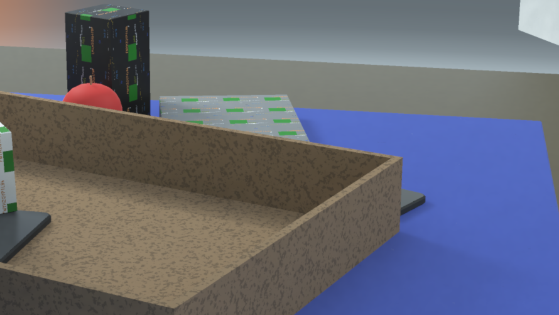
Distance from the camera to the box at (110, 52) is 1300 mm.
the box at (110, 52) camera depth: 1300 mm.
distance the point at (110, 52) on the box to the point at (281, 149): 295 mm.
